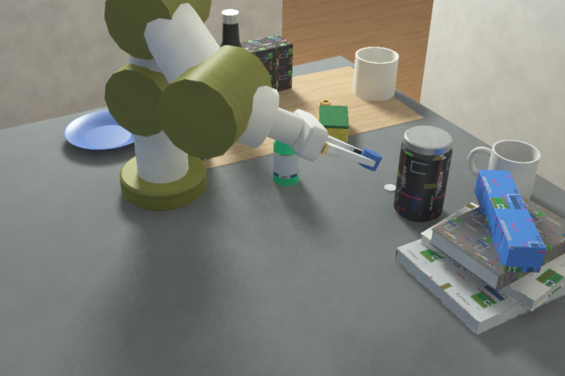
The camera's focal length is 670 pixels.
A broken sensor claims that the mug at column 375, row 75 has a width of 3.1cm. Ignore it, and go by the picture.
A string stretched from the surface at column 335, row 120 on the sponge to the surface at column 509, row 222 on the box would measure 45.7cm.
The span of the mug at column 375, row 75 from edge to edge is 8.8cm.
